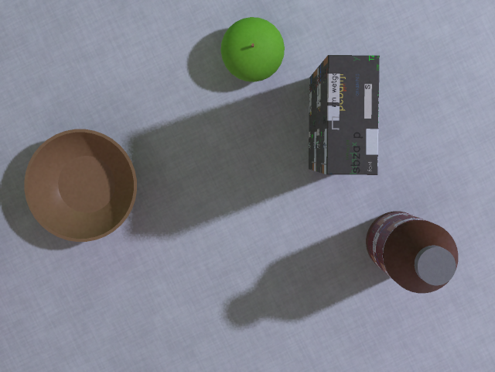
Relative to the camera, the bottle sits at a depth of 69.5 centimetres.
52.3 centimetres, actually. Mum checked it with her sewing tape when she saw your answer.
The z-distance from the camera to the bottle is 52.3 centimetres.
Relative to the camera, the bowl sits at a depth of 63.7 centimetres.
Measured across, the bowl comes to 8 centimetres.
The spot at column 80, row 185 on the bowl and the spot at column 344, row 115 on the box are 23.6 centimetres apart.
